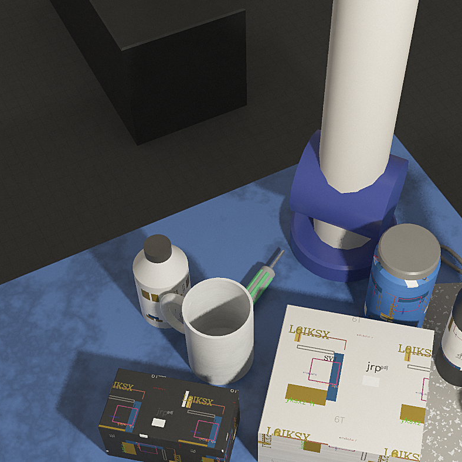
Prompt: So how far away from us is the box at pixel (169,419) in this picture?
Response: About 92 centimeters.

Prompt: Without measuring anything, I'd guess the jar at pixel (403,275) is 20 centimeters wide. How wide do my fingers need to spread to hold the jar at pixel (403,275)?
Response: Approximately 7.1 centimeters.

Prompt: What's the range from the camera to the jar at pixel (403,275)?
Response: Looks like 96 centimeters.

